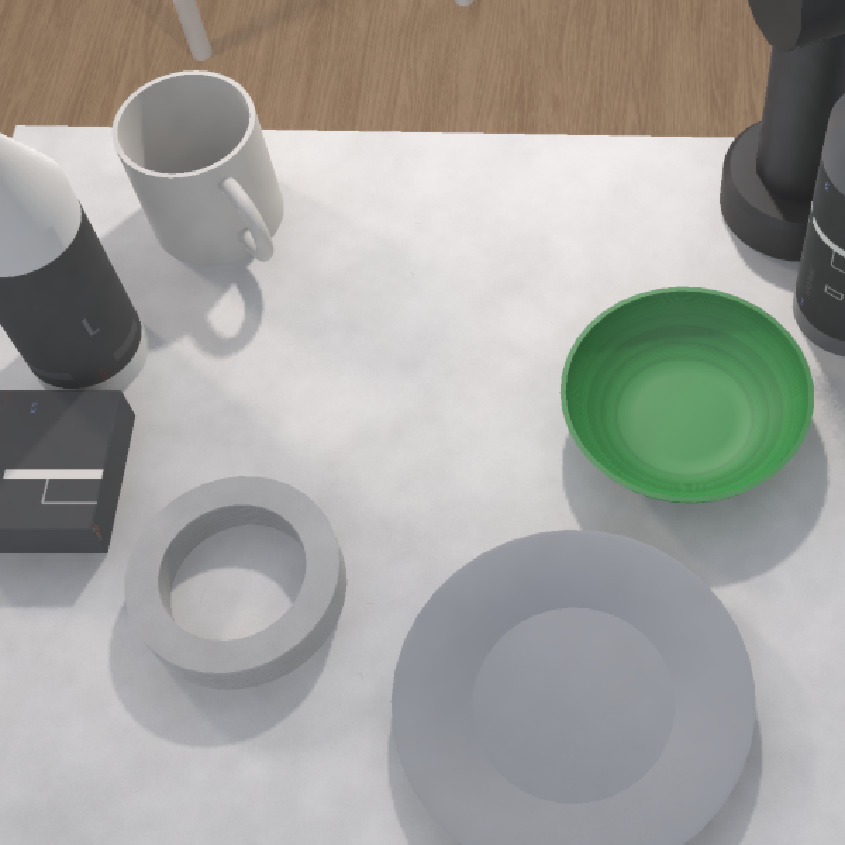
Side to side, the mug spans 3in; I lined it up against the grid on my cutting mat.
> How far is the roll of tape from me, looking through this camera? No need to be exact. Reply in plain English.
28in from the camera.
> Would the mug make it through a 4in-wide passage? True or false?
True
